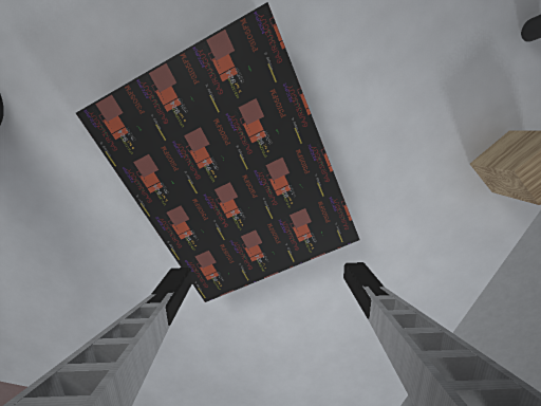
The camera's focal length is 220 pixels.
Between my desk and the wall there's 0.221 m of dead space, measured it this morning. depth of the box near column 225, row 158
The distance from the camera to the box near column 225, row 158 is 0.234 m.
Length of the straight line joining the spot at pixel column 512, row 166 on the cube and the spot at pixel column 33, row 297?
The direct distance between the spot at pixel column 512, row 166 on the cube and the spot at pixel column 33, row 297 works out to 0.653 m.
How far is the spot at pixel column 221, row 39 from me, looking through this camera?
Measured from the camera, the spot at pixel column 221, row 39 is 0.202 m away.
